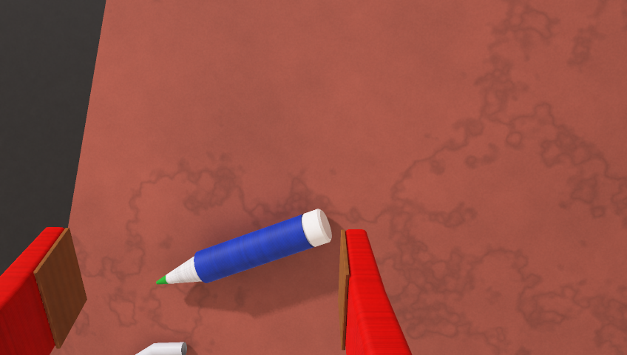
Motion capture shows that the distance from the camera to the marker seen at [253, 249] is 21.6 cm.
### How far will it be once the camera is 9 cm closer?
12.6 cm

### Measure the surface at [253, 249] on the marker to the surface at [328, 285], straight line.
3.7 cm

